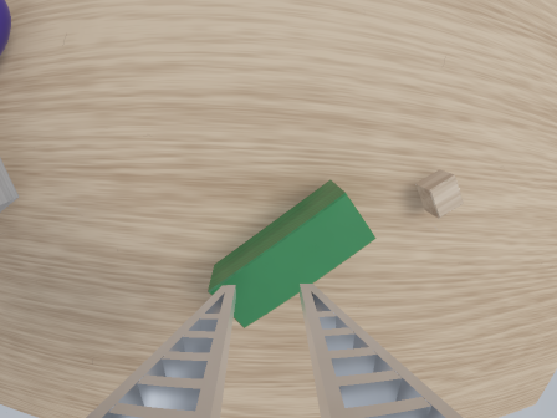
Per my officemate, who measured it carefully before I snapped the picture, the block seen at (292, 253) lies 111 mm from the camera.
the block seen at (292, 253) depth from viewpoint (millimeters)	111
